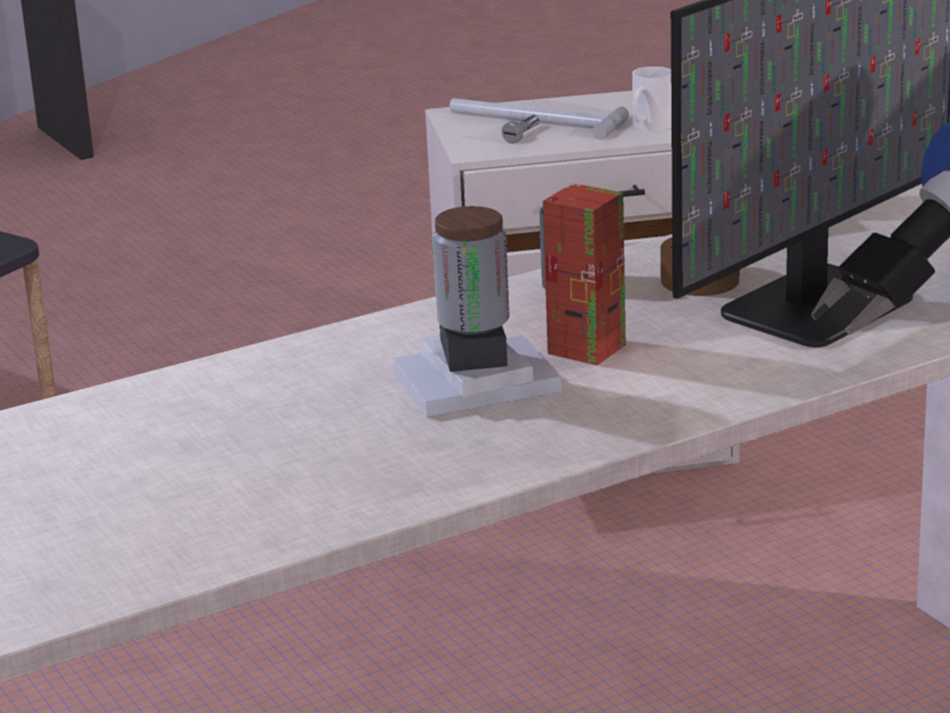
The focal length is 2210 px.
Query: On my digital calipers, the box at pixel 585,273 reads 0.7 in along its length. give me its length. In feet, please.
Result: I think there's been a mix-up: it looks like 0.7 feet, not 0.7 in.
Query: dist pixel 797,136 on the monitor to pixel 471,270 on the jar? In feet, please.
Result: Just about 1.5 feet.
